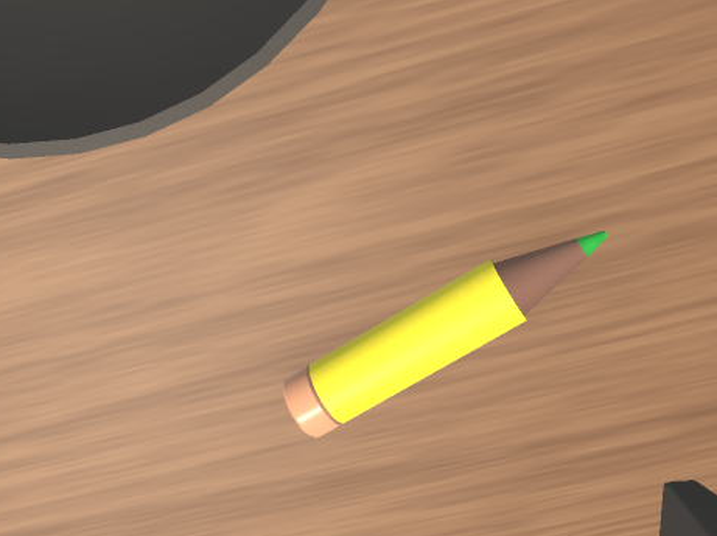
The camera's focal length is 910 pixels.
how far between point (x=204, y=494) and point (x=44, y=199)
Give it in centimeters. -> about 9.3 centimetres
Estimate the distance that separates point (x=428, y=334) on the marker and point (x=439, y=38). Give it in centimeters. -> about 6.9 centimetres
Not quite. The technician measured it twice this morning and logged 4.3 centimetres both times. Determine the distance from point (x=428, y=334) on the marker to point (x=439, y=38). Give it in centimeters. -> 4.3 centimetres
